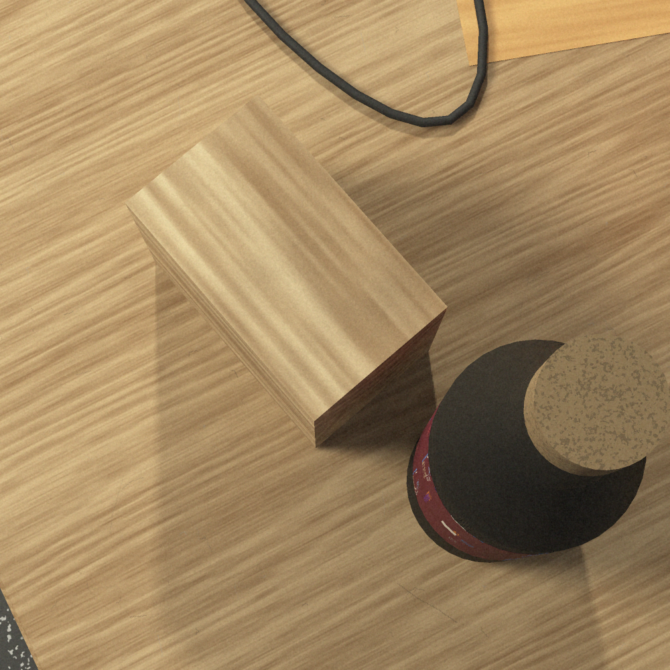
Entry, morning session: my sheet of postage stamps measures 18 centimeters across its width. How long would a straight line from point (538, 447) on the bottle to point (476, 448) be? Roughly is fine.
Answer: 5 centimeters.
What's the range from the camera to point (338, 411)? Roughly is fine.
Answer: 49 centimeters.
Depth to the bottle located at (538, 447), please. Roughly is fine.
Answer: 33 centimeters.
